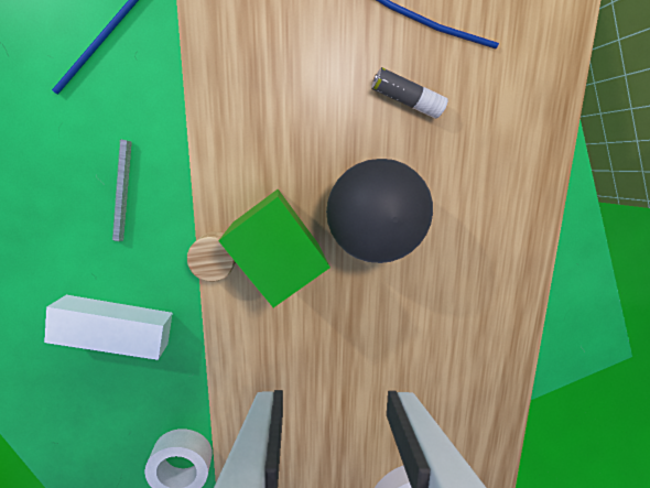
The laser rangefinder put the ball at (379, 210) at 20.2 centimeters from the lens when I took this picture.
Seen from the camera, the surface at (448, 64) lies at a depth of 25.6 centimeters.
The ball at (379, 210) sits 20.2 centimeters from the camera.
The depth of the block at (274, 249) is 20.2 centimeters.
